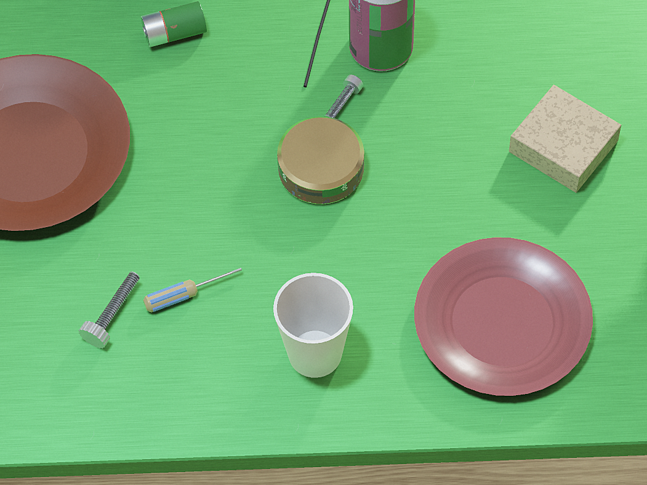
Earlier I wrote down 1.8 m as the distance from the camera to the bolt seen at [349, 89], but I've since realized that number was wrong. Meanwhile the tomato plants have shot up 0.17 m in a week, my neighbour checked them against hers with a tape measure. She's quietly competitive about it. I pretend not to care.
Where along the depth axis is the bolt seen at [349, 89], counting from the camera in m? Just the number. 2
